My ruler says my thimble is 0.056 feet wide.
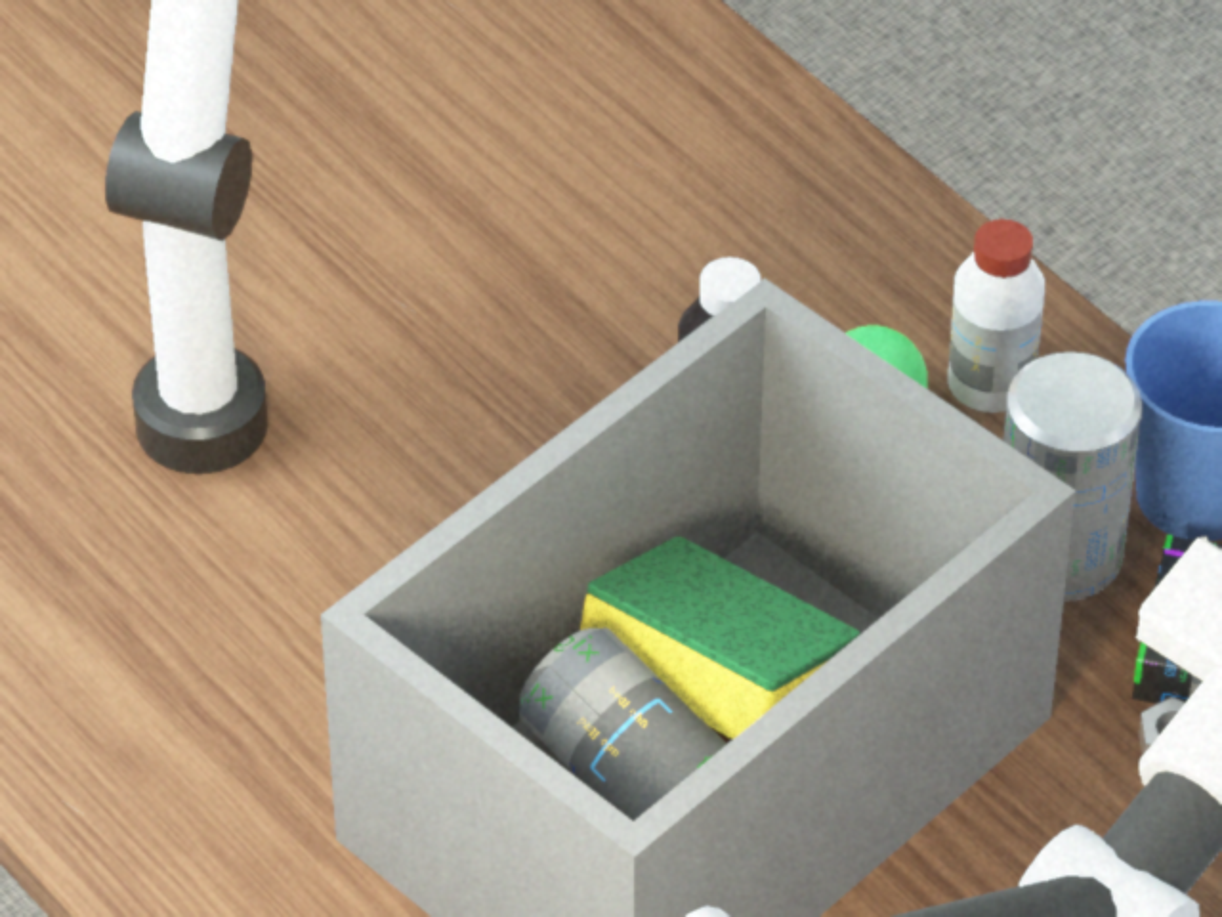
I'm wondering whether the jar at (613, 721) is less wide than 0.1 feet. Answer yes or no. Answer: No
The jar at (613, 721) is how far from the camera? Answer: About 7.3 feet
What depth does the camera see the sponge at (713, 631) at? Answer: About 7.5 feet
